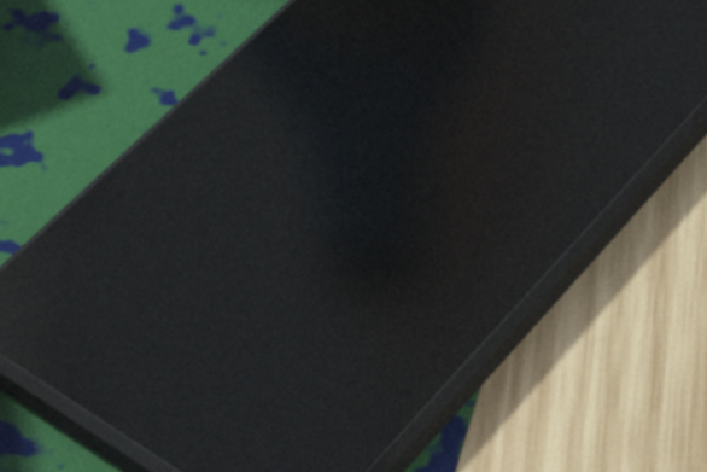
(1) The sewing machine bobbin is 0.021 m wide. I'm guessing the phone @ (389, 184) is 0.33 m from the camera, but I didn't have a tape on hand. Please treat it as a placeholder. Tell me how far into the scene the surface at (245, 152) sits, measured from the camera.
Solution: 0.4 m
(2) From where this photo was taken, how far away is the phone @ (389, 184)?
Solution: 0.4 m
